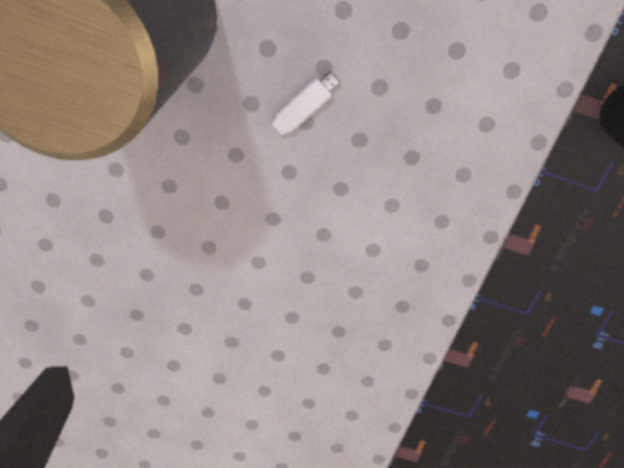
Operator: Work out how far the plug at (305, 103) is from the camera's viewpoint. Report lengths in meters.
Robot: 0.342 m
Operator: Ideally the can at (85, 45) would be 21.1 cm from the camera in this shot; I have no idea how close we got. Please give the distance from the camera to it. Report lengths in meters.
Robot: 0.219 m
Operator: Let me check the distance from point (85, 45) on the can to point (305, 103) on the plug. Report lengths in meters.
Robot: 0.142 m
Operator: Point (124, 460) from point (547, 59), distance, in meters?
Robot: 0.369 m
